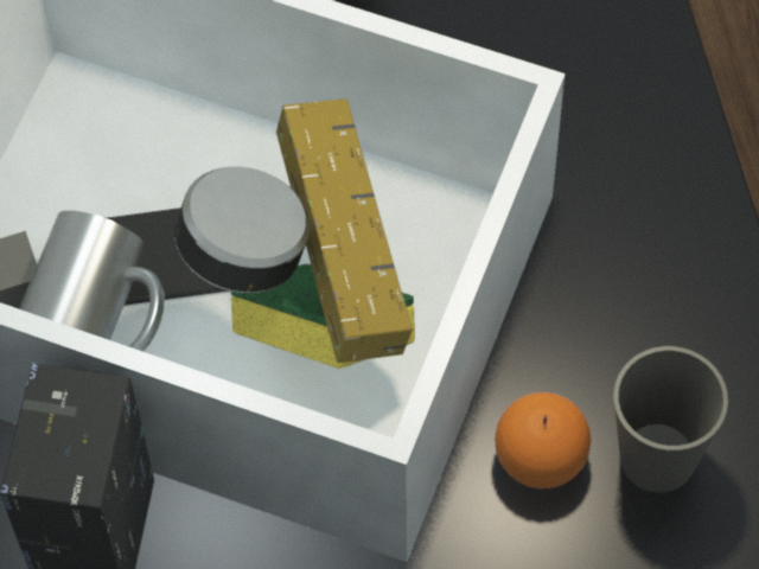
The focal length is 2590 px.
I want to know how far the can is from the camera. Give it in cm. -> 167cm
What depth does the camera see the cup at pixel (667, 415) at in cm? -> 177cm
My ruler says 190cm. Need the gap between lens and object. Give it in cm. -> 190cm
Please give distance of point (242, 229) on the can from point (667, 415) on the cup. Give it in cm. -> 35cm
